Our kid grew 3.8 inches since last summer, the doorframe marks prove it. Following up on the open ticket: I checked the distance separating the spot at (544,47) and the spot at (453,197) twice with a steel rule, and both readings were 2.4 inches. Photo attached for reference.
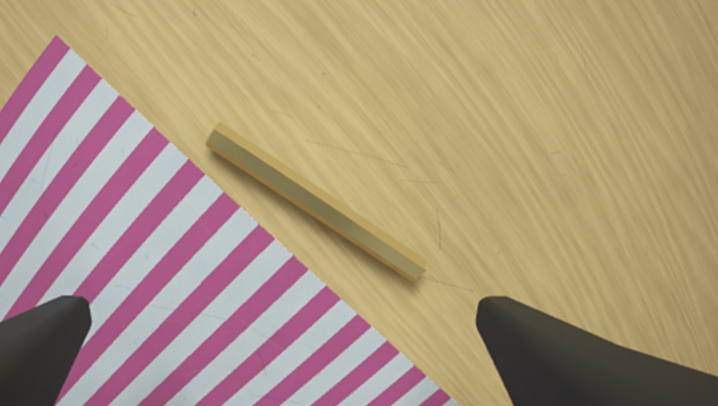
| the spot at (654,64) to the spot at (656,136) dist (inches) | 1.1 |
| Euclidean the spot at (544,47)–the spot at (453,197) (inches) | 2.4 |
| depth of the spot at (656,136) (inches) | 7.2 |
